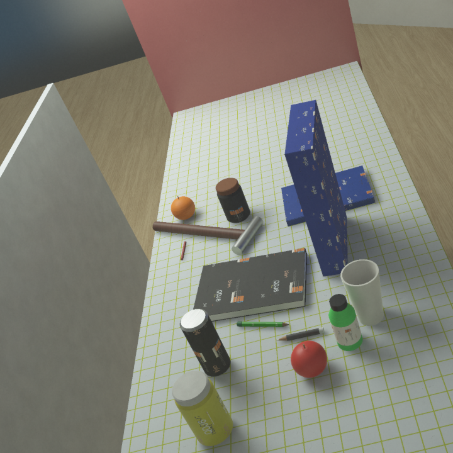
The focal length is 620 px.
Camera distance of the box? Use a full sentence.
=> Relative to the camera, the box sits at a depth of 114.6 centimeters.
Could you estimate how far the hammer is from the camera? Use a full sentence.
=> The distance from the camera to the hammer is 147.4 centimeters.
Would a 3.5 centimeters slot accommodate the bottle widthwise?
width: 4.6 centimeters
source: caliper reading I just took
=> no
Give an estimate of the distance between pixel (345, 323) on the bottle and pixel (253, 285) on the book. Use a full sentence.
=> Measured in 3D, the distance from pixel (345, 323) on the bottle to pixel (253, 285) on the book is 28.4 centimeters.
